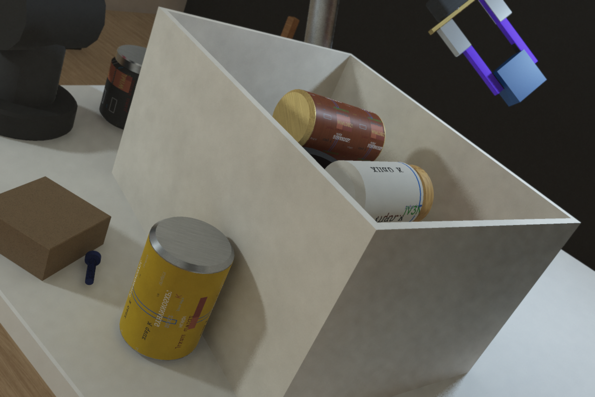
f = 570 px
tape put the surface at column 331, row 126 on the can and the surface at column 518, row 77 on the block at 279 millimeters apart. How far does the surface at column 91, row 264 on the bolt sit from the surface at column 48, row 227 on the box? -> As the crow flies, the surface at column 48, row 227 on the box to the surface at column 91, row 264 on the bolt is 42 millimeters.
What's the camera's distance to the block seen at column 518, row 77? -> In camera coordinates, the block seen at column 518, row 77 has a depth of 621 millimeters.
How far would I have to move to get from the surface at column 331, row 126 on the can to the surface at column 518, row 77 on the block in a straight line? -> The straight-line distance between the surface at column 331, row 126 on the can and the surface at column 518, row 77 on the block is 279 millimeters.
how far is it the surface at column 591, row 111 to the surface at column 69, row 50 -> The surface at column 591, row 111 and the surface at column 69, row 50 are 2207 millimeters apart.
